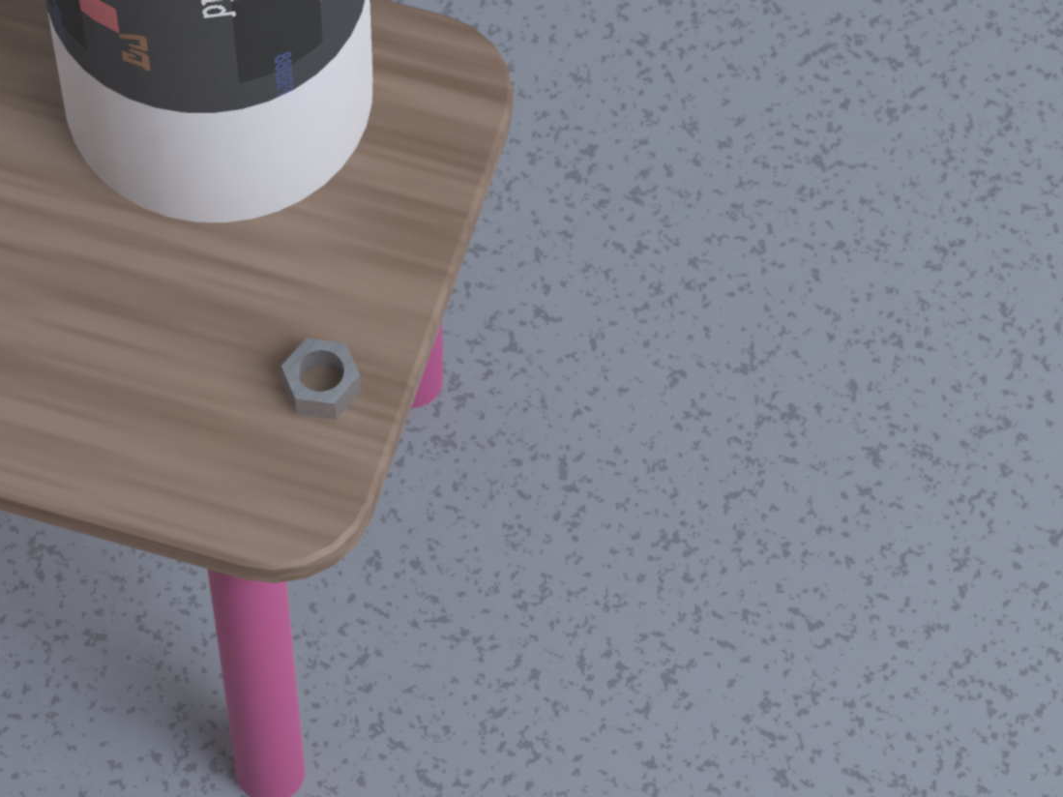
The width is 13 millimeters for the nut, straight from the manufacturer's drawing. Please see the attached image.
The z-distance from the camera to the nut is 638 millimeters.
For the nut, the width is 13 millimeters.
